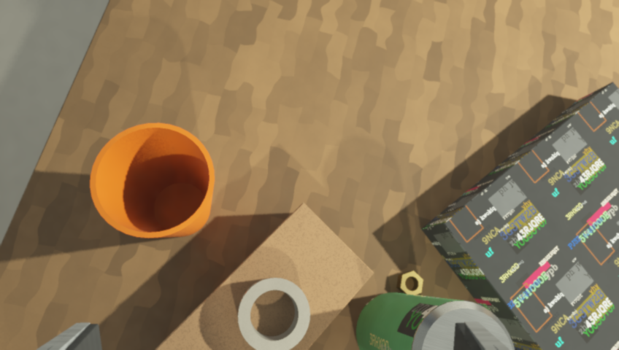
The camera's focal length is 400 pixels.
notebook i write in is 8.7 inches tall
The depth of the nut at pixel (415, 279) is 13.8 inches.
